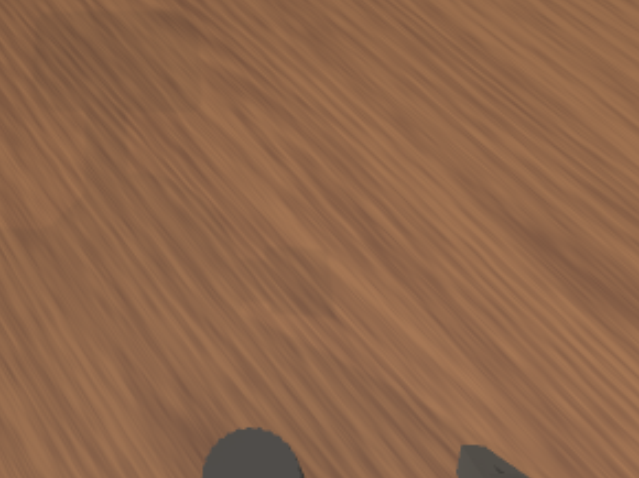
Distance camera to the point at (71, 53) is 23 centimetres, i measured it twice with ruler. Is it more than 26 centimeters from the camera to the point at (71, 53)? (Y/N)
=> N.
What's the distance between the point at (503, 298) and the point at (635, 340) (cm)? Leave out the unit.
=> 3.1
